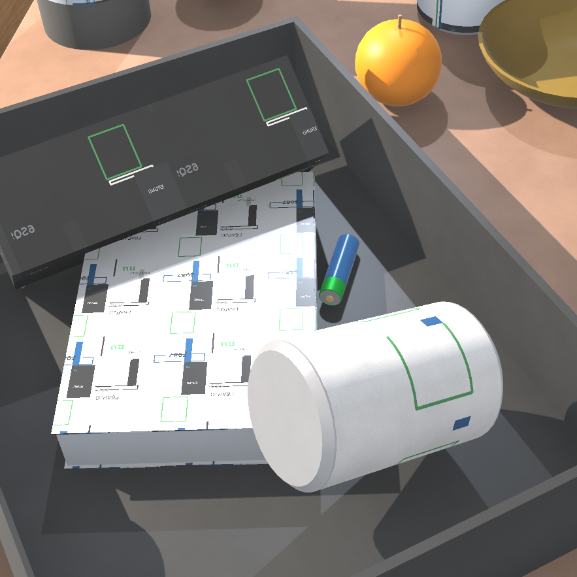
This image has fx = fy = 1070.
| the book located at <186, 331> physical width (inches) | 5.5 |
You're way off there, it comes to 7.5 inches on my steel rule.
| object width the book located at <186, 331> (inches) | 7.5 |
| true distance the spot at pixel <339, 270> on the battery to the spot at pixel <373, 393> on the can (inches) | 9.7 |
